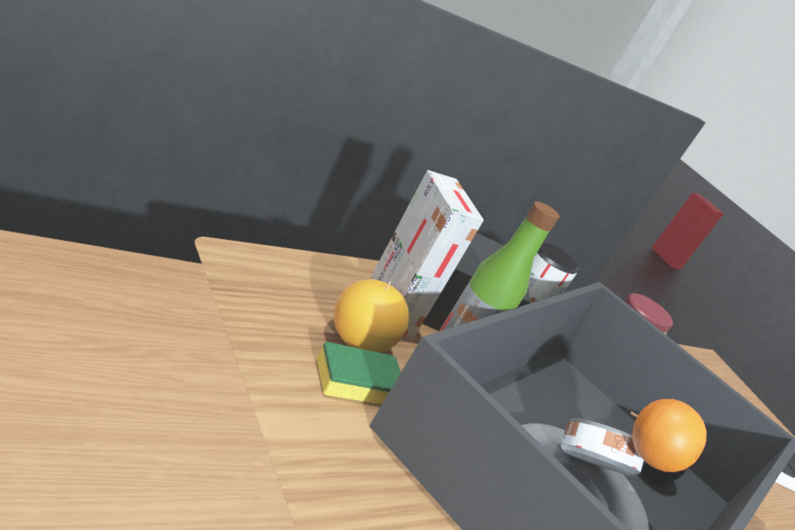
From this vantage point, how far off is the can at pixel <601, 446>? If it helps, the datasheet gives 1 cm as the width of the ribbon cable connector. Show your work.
Real span ≈ 4.2 cm
Edge pixels: (598, 465), (610, 427)
Span in pixels = √((610 − 598)² + (465 − 427)²) = 40 px
Focal length ≈ 730 px
Distance from the camera = focal length × real span / span in pixels = 730 × 4.2 / 40 = 76.7 cm
